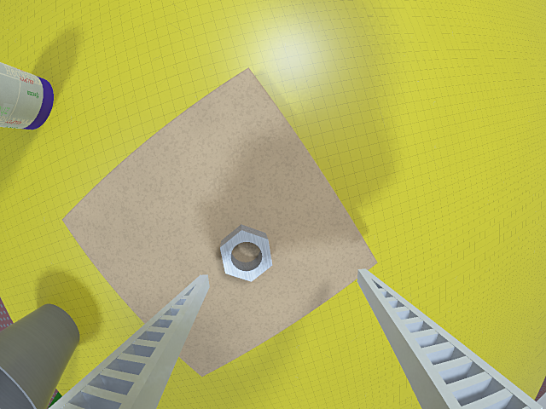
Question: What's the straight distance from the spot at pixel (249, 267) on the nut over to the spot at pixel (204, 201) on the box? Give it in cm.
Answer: 4.4 centimetres

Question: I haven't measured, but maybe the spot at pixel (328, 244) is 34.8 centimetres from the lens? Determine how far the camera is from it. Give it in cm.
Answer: 16.4 centimetres

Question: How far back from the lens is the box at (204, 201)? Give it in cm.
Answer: 15.1 centimetres

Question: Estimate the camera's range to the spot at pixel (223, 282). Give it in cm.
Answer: 16 centimetres

